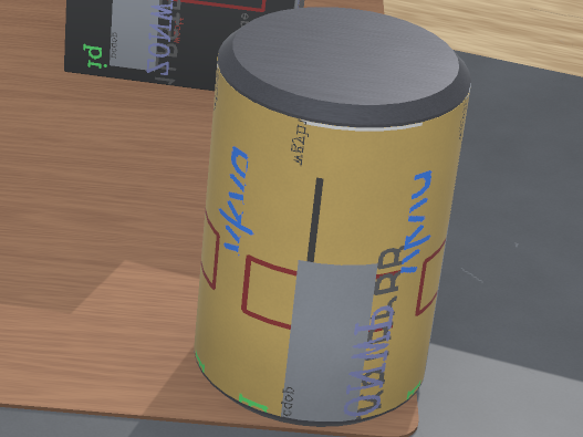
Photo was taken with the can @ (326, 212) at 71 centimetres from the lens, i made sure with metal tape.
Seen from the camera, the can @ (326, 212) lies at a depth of 71 centimetres.
